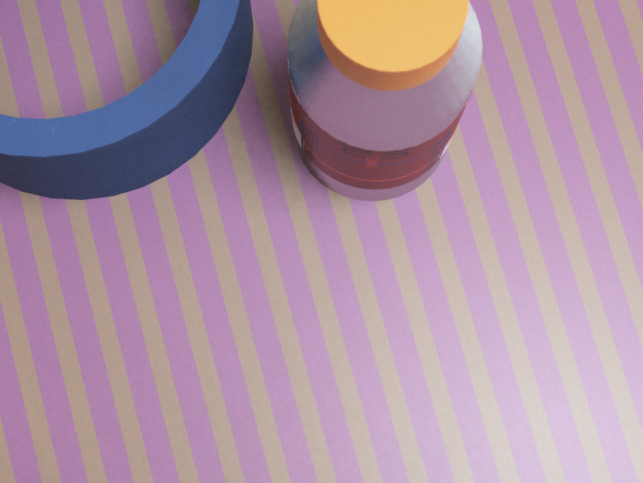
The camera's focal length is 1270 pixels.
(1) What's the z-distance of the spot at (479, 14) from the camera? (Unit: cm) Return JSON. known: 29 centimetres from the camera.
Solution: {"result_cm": 29}
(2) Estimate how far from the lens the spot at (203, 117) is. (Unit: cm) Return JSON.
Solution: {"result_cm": 26.6}
